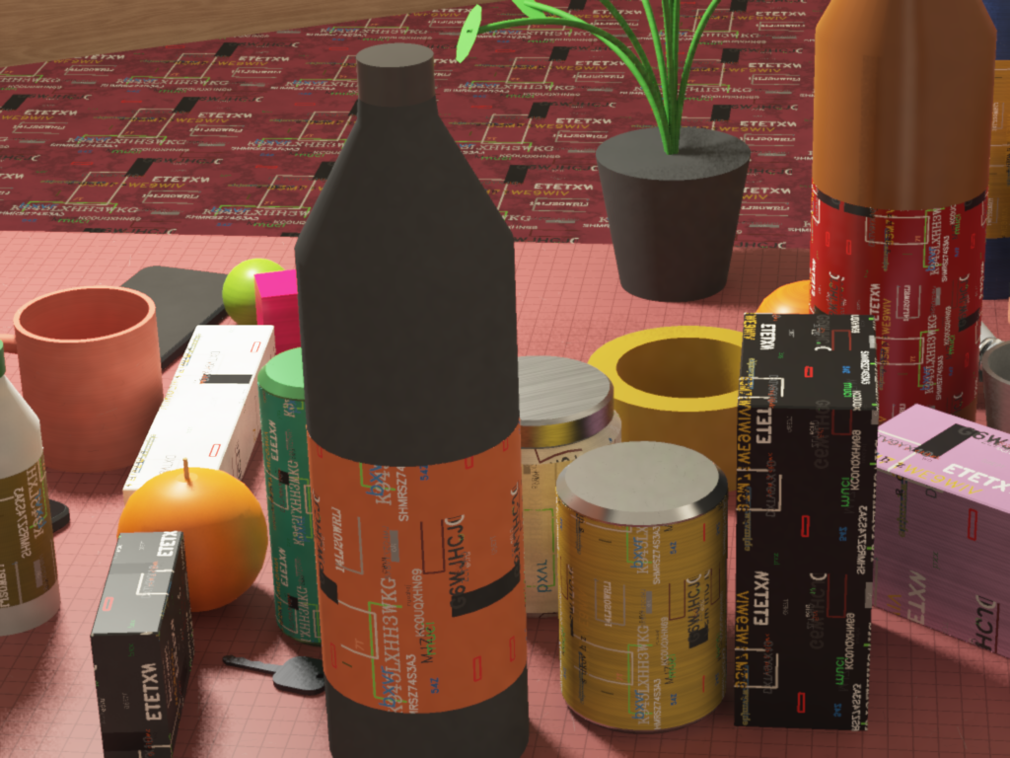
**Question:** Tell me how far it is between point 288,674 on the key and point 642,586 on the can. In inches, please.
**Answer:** 7.2 inches.

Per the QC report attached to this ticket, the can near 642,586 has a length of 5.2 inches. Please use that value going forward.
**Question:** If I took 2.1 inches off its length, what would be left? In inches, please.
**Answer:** 3.1 inches.

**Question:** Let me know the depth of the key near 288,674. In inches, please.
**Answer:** 47.4 inches.

